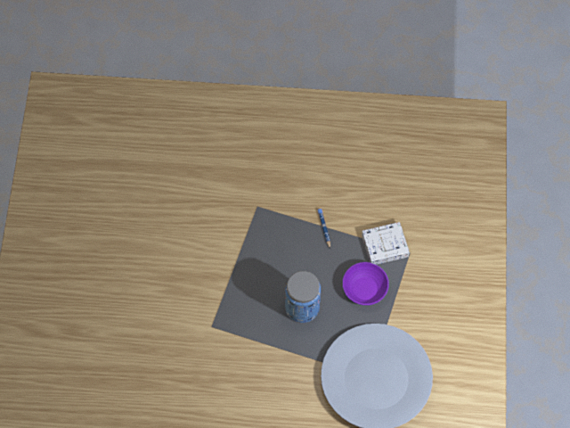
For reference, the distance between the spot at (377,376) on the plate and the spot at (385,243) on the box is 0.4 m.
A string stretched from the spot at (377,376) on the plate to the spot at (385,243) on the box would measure 0.4 m.
